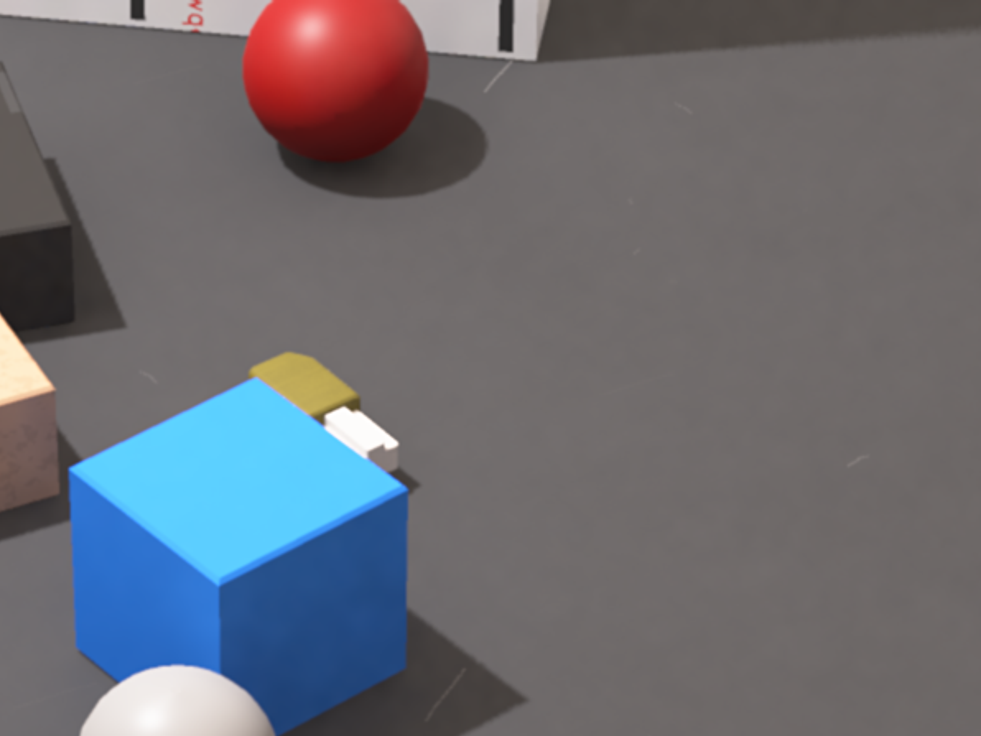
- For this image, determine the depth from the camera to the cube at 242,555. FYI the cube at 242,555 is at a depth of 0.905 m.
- 0.905 m
